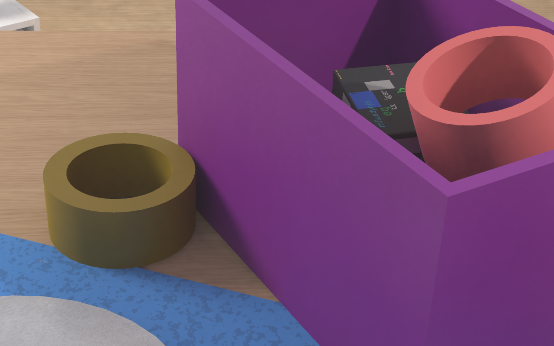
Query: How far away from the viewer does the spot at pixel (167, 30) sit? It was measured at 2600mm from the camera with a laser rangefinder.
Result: 2600mm.
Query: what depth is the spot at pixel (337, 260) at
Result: Depth: 582mm.
